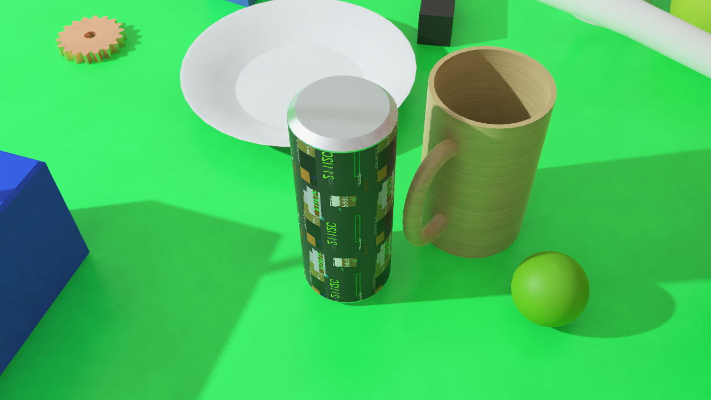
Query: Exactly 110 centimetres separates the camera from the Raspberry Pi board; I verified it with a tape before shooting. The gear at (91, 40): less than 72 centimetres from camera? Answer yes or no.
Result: Yes
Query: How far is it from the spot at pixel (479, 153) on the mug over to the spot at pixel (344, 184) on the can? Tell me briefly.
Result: About 8.1 centimetres.
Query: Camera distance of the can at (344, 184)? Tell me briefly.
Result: That's 33.2 centimetres.
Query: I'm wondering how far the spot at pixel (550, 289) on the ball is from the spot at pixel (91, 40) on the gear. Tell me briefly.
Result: Estimated: 41.7 centimetres.
